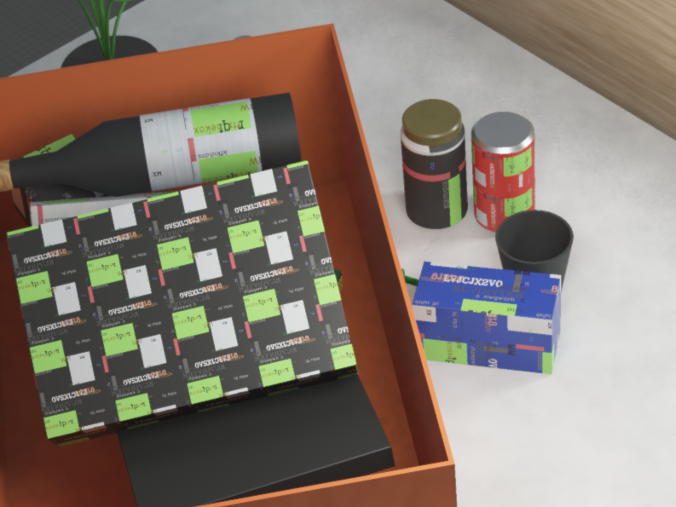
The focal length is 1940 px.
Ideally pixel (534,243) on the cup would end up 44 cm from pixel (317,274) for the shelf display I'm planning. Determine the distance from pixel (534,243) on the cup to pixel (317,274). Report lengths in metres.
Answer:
0.36 meters
